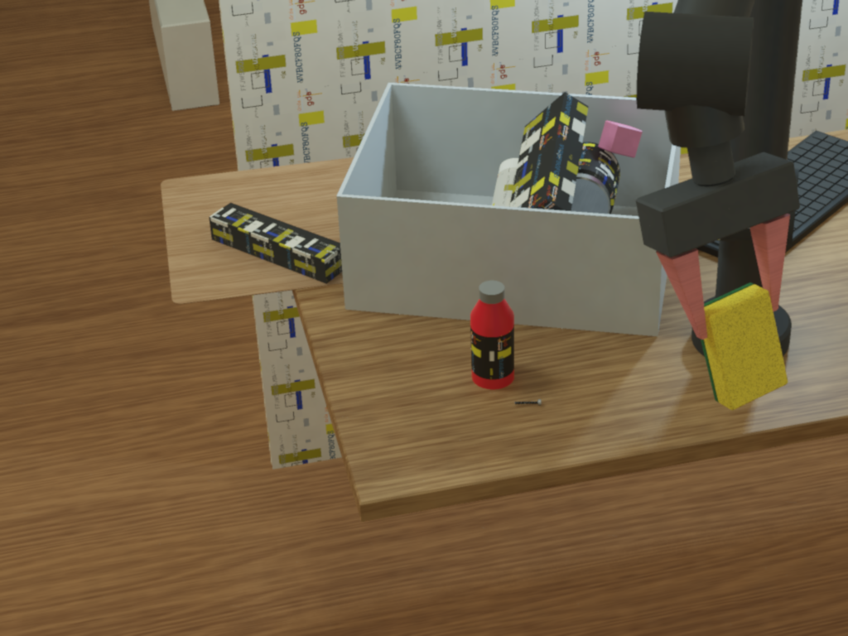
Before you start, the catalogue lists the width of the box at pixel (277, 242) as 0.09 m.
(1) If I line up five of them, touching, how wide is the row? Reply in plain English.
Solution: That would be 0.45 m.
